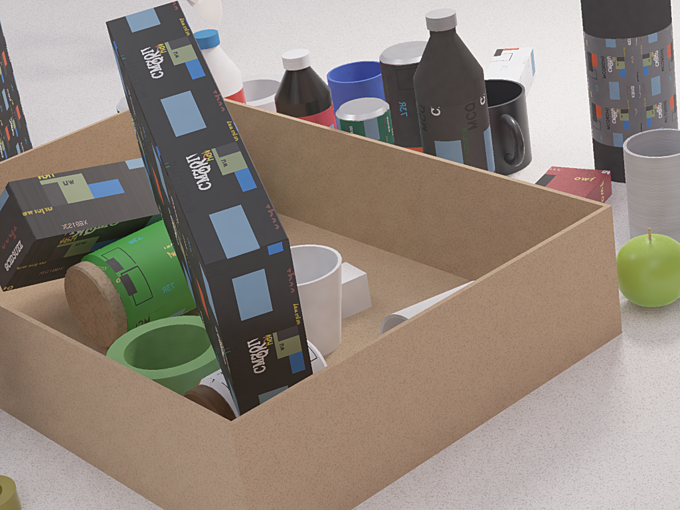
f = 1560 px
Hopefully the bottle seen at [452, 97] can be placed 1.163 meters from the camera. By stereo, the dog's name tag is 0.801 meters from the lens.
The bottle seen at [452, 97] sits 1.511 meters from the camera.
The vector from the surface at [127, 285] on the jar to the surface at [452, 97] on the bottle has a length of 0.369 meters.
